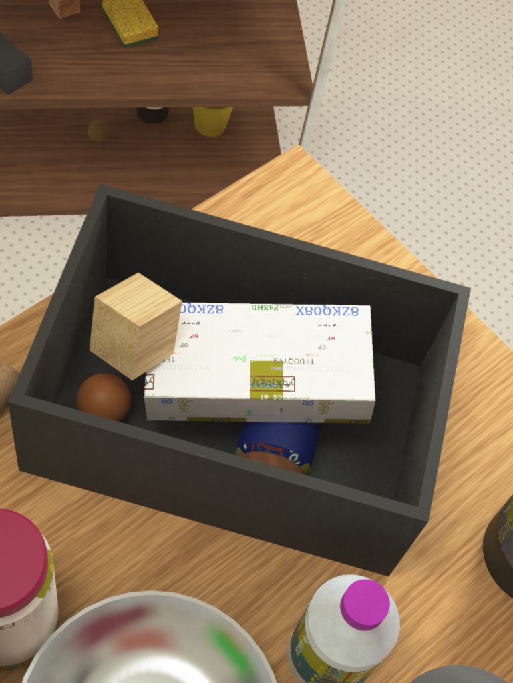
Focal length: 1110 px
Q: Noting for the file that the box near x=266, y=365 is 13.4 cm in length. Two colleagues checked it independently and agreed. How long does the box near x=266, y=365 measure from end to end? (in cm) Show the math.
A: Physical size: about 13.4 cm (given)
So the length is 13.4 cm.
